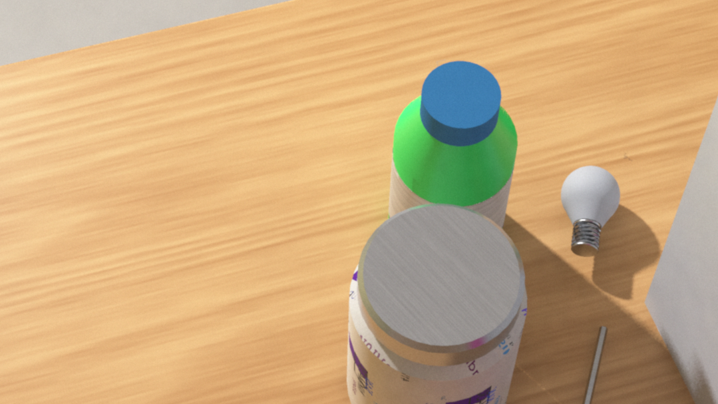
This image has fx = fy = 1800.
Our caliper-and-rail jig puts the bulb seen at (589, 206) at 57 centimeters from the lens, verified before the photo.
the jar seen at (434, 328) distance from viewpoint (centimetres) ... 48
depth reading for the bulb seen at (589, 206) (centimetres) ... 57
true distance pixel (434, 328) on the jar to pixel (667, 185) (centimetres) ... 14
